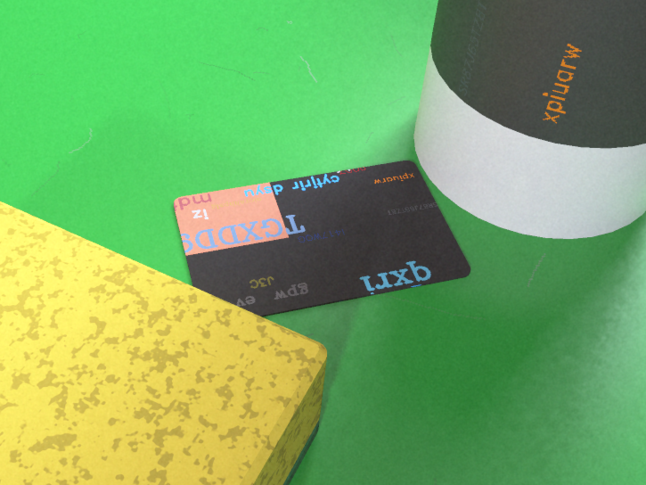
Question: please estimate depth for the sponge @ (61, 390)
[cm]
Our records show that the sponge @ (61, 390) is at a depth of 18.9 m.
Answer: That 18.9 m doesn't fit this picture. I'd estimate 18.9 centimetres.

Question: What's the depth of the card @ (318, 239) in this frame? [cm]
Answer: 27.4 centimetres

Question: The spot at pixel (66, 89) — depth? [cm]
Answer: 31.7 centimetres

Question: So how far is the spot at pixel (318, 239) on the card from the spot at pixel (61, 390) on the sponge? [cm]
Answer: 10.8 centimetres

